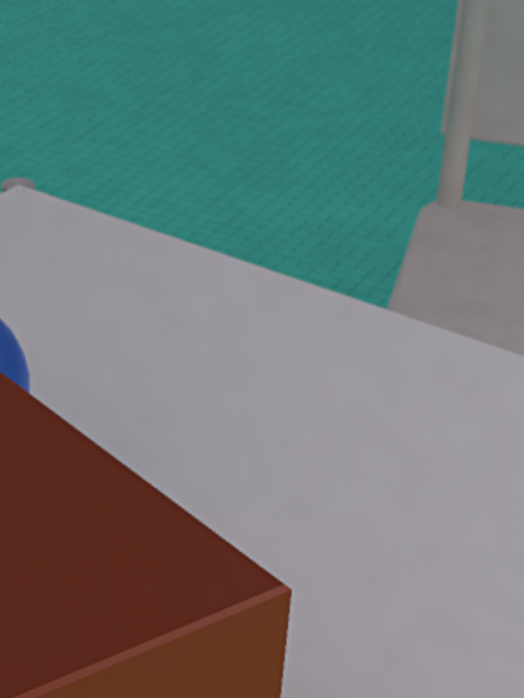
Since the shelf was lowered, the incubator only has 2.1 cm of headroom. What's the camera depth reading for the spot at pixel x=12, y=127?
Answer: 363.5 cm.
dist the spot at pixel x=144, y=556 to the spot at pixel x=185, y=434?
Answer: 15 cm.
